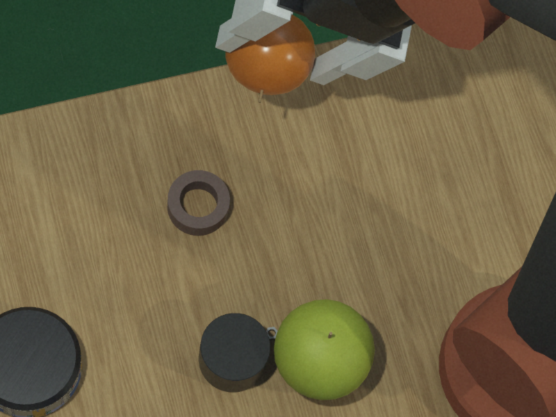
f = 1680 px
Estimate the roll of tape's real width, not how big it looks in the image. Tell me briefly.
Approximately 0.05 meters.
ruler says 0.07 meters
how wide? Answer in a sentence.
It's 0.07 meters.
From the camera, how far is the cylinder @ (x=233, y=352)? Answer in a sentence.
The depth is 1.81 meters.
